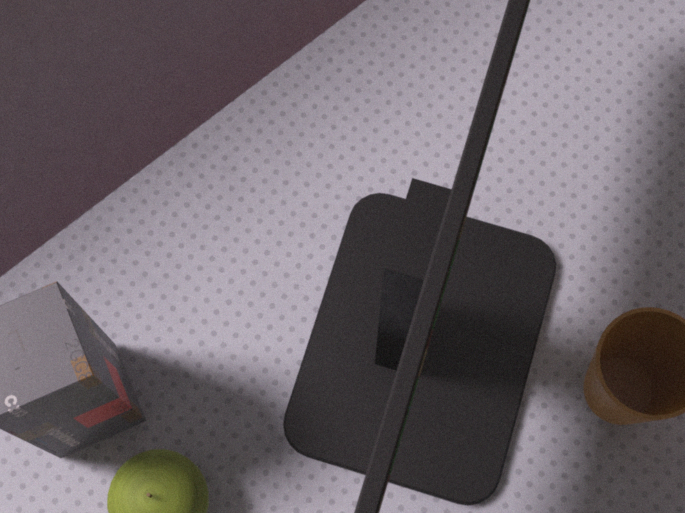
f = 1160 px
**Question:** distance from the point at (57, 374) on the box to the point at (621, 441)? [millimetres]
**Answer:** 431 mm

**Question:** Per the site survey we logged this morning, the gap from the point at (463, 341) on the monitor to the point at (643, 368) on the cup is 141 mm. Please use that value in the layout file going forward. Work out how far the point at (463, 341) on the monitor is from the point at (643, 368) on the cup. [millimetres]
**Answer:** 141 mm

